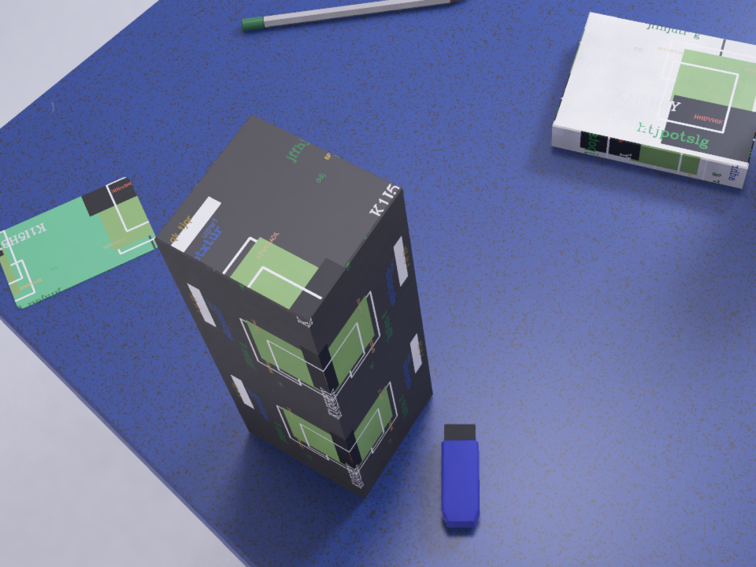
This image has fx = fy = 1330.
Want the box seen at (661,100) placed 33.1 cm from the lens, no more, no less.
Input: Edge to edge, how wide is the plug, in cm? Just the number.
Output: 1.9
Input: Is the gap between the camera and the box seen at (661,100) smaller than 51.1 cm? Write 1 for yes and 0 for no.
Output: 0
